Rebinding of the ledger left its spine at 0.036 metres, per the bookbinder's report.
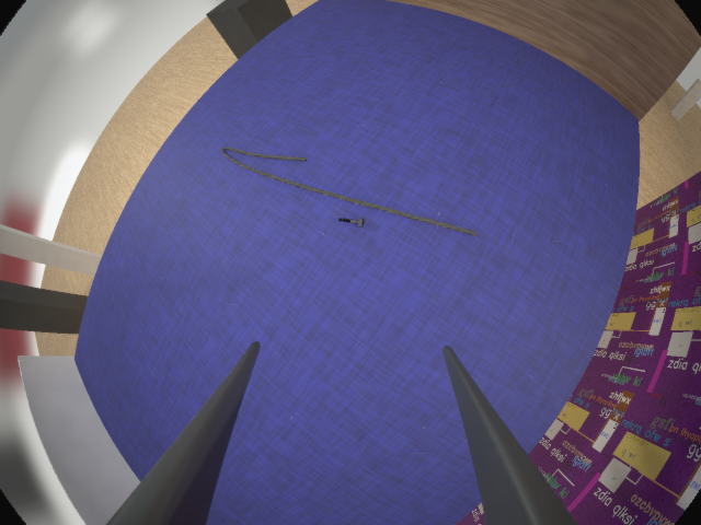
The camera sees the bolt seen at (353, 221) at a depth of 0.267 metres.
